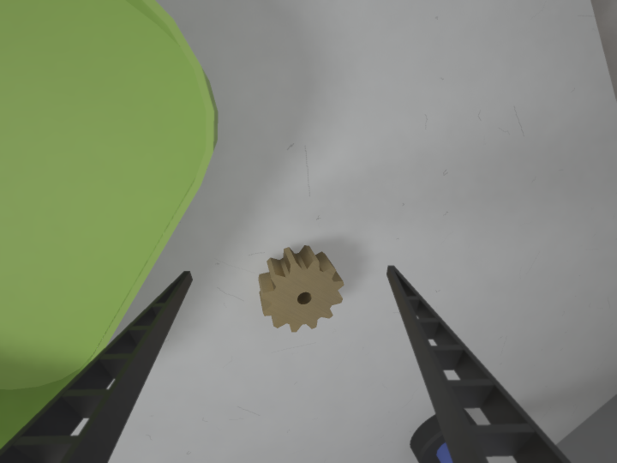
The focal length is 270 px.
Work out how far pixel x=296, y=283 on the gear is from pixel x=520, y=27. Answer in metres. 0.217
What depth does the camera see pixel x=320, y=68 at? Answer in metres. 0.148
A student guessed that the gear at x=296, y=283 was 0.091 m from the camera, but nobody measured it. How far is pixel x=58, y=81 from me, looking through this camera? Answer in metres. 0.119
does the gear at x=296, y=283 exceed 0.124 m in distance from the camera Yes.
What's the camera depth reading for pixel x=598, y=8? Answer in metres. 0.329
